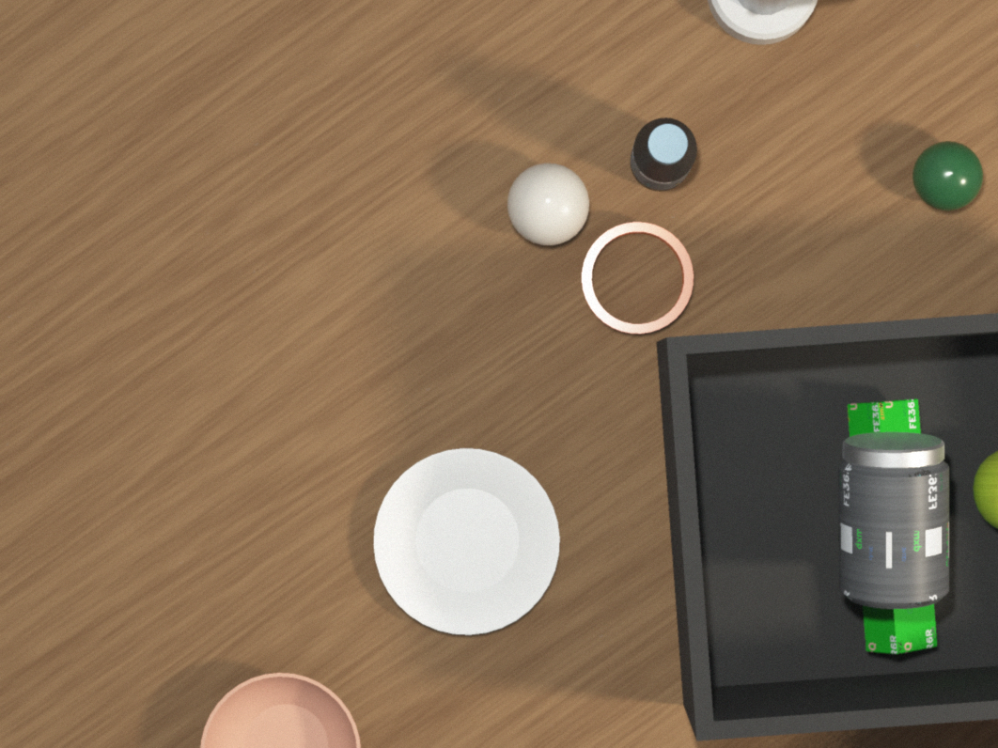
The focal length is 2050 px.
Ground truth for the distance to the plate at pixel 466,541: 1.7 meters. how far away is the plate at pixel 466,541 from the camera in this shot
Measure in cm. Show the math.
Distance = 170.0 cm (your figure)
Answer: 170.0 cm
